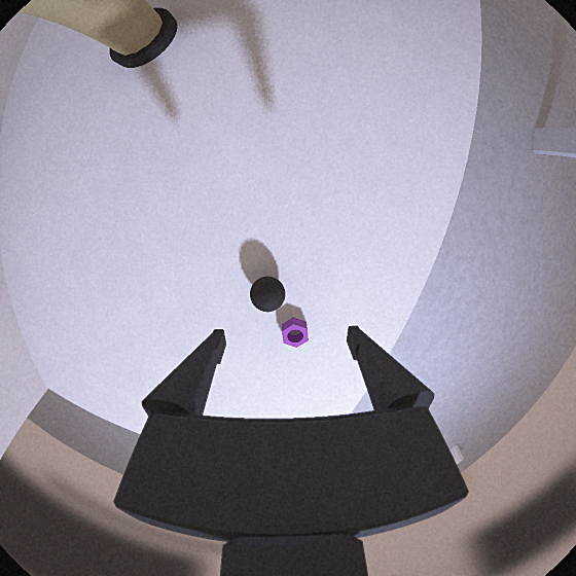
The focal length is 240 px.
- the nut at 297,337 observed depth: 30.9 centimetres
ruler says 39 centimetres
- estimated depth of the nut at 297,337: 39 centimetres
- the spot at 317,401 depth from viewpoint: 47.8 centimetres
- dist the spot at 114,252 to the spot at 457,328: 212.8 centimetres
